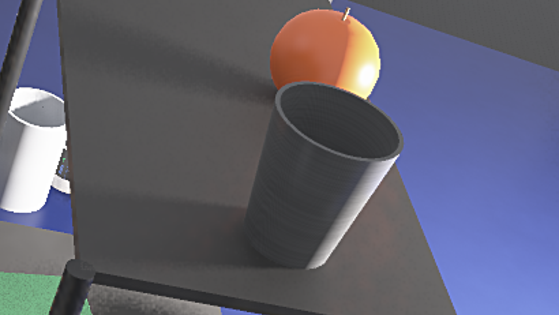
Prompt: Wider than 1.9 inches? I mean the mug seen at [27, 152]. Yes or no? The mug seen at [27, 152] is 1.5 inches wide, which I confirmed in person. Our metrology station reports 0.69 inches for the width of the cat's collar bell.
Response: no

